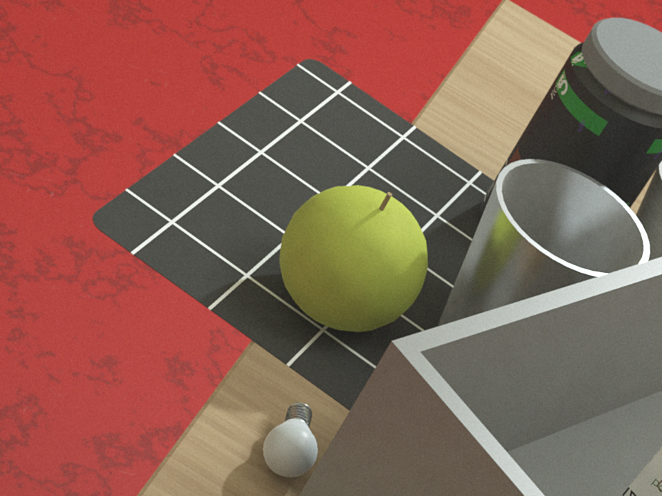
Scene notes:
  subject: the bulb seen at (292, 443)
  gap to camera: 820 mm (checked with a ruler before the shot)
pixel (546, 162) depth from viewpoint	938 mm
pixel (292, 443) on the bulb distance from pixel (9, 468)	966 mm
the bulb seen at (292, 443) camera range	820 mm
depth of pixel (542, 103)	1004 mm
